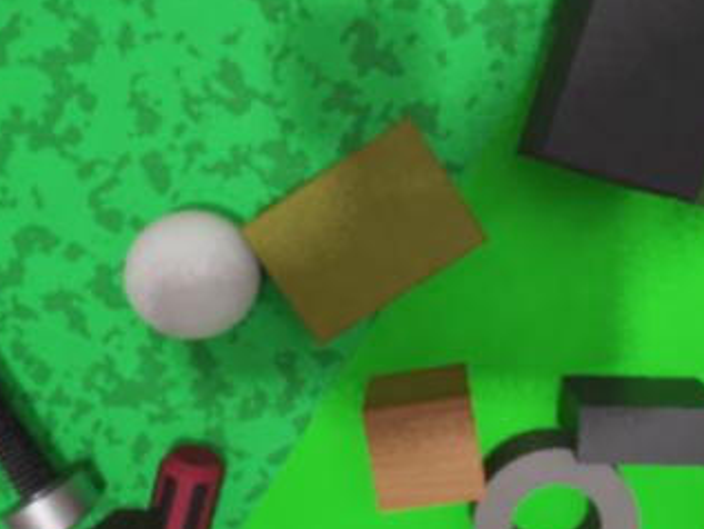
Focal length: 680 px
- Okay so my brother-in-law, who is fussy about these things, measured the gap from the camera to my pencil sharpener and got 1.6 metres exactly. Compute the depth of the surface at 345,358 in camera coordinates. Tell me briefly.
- Around 0.252 metres.
